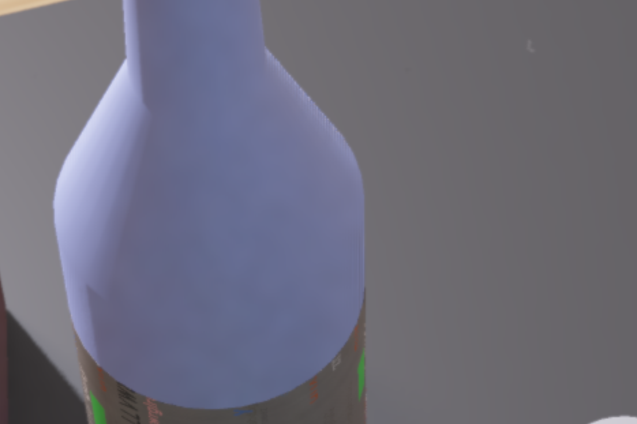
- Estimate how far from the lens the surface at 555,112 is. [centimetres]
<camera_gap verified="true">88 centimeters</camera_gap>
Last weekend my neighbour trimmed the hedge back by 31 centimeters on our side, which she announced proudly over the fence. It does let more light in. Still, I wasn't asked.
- 88 centimeters.
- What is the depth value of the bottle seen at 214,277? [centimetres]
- 60.1 centimeters from the camera.
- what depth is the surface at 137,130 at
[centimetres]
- That's 58.7 centimeters.
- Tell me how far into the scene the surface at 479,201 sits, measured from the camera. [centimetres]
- The camera is 85.8 centimeters from the surface at 479,201.
